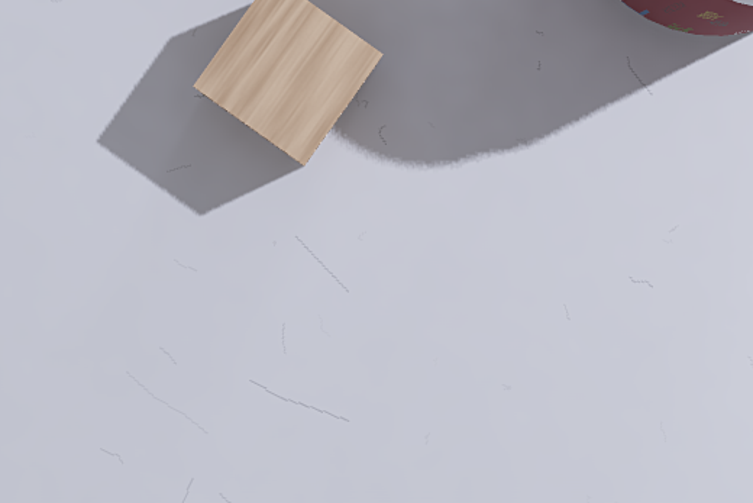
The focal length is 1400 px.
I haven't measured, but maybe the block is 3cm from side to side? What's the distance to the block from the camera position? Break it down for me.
Physical span: about 3.8 cm
Opposite edges: (232, 31), (343, 110)
Apparent span = sqrt((343 - 232)^2 + (110 - 31)^2) = 136 px
Depth = focal length * physical span / apparent span = 1400 * 3.8 / 136 = 39.1 cm
